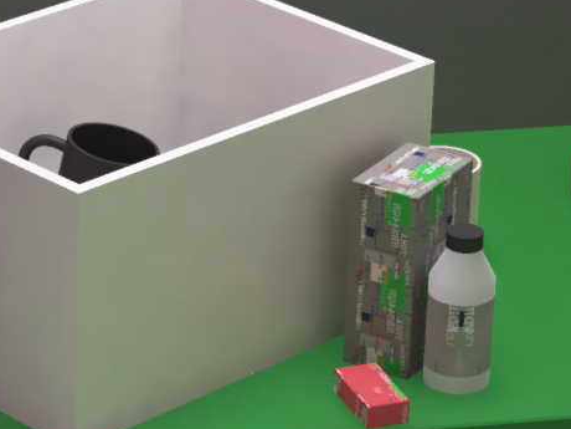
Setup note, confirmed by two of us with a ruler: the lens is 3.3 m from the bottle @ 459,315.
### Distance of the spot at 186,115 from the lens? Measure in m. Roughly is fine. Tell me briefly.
3.7 m.

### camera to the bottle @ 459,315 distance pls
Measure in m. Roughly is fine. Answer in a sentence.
The camera is 3.3 m from the bottle @ 459,315.

